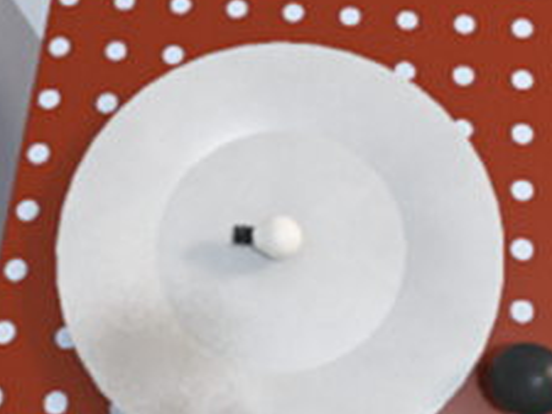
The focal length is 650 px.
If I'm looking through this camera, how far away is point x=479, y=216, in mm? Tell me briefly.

Approximately 365 millimetres.

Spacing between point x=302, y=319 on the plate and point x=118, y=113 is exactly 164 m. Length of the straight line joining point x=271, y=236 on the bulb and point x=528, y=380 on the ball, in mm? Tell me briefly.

Roughly 151 millimetres.

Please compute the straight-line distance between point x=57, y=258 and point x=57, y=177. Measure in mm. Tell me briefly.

About 56 millimetres apart.

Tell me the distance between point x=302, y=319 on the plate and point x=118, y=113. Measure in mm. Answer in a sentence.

About 164 millimetres, going by the photo. Is 164 m a typo?

